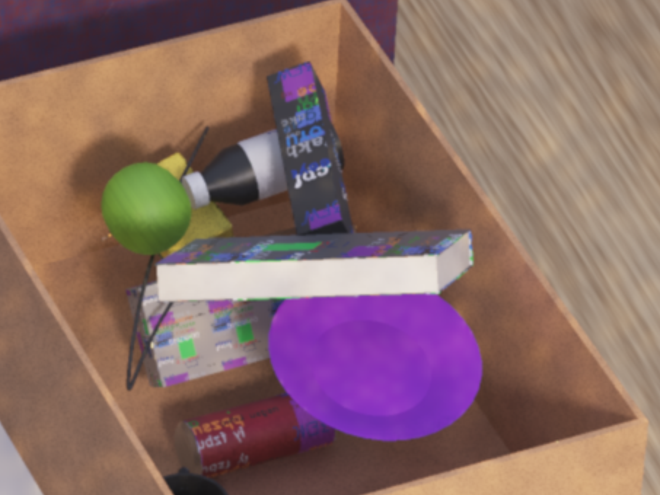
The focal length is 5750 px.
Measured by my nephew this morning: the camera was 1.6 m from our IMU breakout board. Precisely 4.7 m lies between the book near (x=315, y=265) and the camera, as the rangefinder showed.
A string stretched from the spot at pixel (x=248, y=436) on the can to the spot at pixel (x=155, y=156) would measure 0.3 m.
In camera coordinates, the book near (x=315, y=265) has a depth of 4.7 m.
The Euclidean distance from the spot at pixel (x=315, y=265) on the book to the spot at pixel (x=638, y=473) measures 0.3 m.
